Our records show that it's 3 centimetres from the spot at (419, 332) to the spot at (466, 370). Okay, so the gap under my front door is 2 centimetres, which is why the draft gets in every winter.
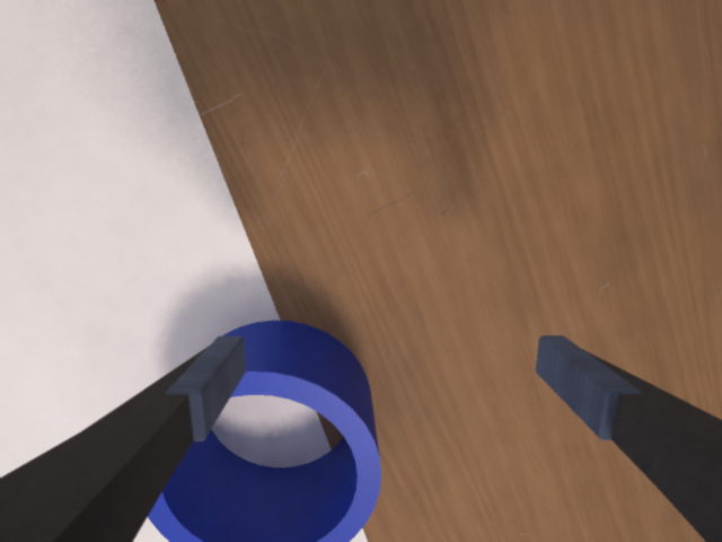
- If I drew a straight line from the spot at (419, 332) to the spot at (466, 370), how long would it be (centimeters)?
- 3 centimetres
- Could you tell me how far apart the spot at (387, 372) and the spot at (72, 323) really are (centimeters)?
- About 14 centimetres
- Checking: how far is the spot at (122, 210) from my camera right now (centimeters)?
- About 14 centimetres
